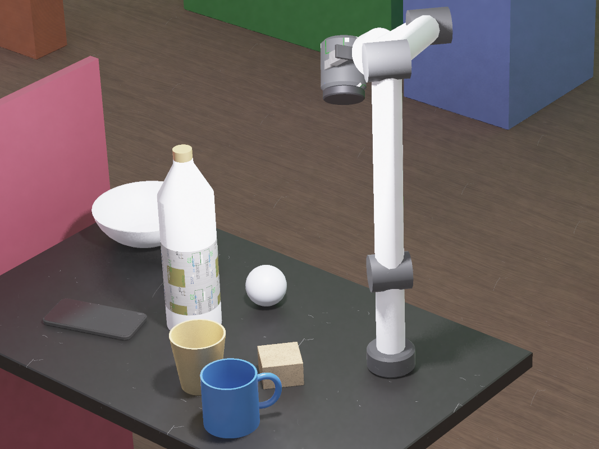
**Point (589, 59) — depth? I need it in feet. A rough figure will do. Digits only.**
18

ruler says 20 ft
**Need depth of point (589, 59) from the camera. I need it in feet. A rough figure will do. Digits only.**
20

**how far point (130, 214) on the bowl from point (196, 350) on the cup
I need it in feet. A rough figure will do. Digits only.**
2

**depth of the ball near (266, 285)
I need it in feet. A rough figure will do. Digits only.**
12

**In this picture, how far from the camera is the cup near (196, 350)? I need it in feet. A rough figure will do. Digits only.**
11

